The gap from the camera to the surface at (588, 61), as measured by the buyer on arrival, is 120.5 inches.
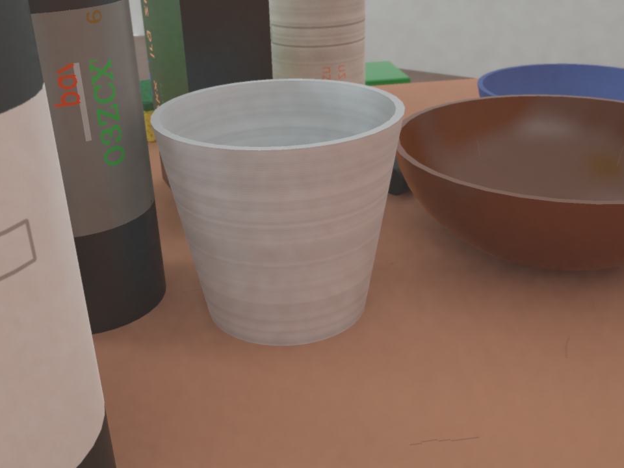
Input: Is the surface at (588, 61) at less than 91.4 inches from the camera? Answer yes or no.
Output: no
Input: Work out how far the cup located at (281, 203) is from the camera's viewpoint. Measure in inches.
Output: 8.8
